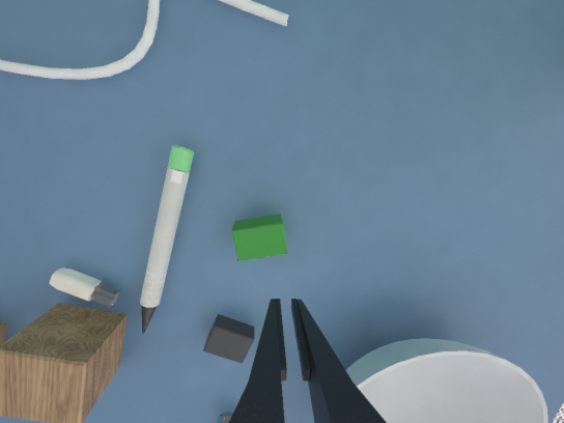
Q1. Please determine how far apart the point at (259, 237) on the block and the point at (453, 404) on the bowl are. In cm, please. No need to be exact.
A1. approx. 25cm

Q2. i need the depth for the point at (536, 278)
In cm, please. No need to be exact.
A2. approx. 22cm

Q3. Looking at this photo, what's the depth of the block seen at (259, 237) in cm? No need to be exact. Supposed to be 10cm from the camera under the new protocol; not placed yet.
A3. approx. 16cm

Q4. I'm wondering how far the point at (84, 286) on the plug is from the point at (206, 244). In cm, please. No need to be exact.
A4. approx. 9cm

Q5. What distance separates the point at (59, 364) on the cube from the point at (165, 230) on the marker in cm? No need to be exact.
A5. approx. 10cm

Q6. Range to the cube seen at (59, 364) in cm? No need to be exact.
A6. approx. 14cm

